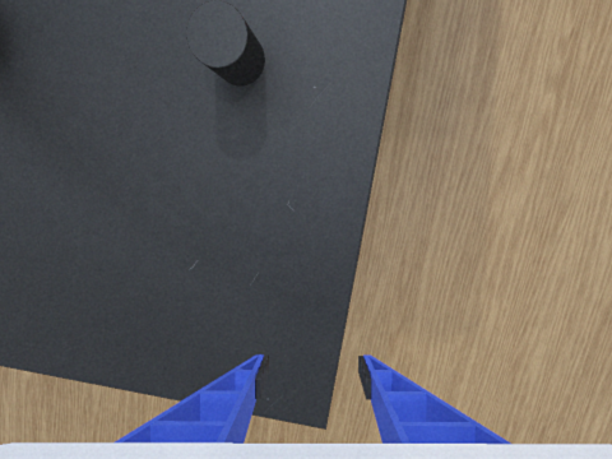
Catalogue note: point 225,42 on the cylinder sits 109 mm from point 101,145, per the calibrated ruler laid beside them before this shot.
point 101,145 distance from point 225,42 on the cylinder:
109 mm
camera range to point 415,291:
757 mm
